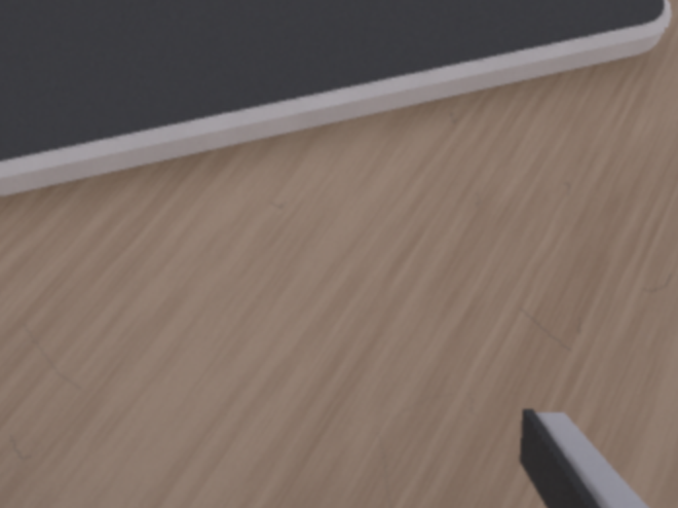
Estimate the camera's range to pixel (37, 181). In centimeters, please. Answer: around 16 cm
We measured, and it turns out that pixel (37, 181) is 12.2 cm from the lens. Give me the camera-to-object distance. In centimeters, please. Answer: 12.2 cm
